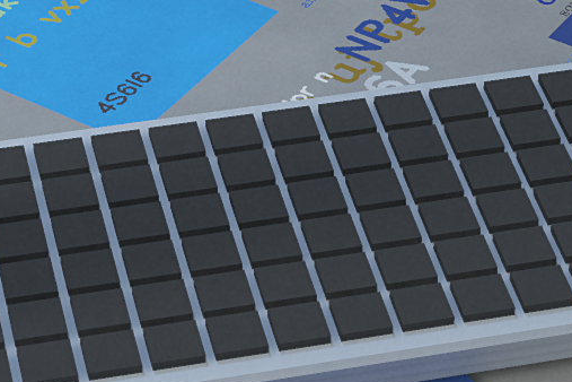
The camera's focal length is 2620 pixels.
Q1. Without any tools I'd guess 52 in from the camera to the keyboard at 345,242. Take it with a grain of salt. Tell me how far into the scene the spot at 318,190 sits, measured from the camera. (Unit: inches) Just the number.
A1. 33

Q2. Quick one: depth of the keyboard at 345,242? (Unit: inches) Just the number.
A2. 32

